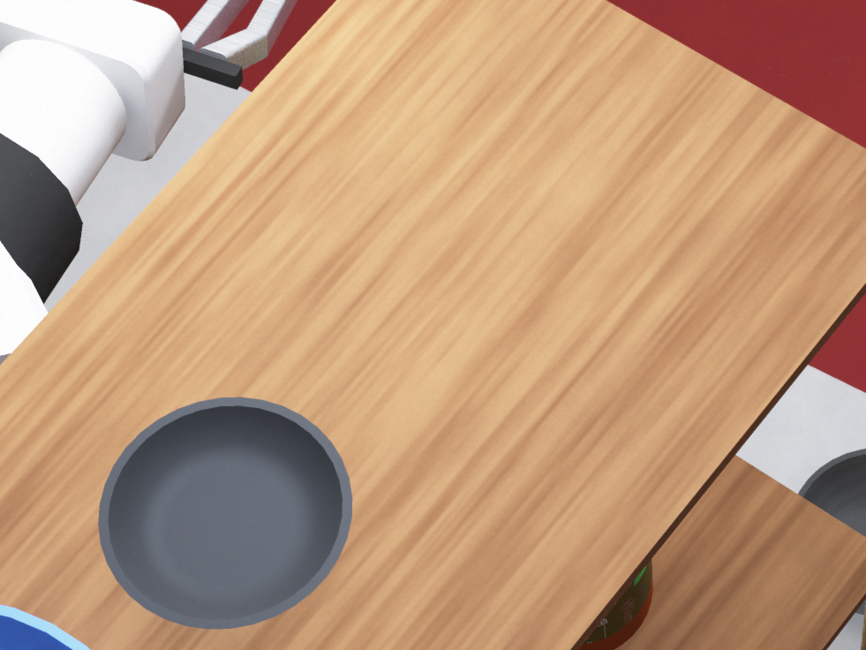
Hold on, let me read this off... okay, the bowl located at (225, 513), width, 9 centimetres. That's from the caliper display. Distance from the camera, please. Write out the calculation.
Real size = 9.0 cm (as stated)
Opposite edges: (99, 513), (351, 513)
Apparent size = 351 - 99 = 252 px
Focal length ≈ 2910 px
Depth = focal length · real size / apparent size = 2910 · 9.0 / 252 = 103.9 cm
